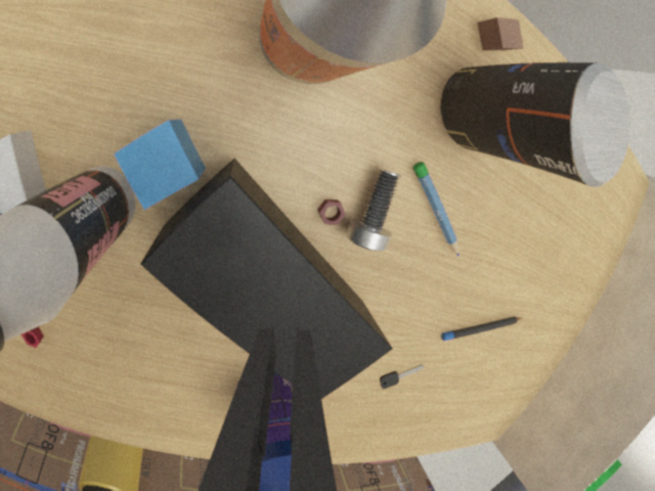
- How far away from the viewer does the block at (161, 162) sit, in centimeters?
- 15.2cm
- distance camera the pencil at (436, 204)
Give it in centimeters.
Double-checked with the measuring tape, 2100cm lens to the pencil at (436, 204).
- About 23.5cm, going by the photo. Is 2100cm a typo?
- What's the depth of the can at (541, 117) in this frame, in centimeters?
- 12.5cm
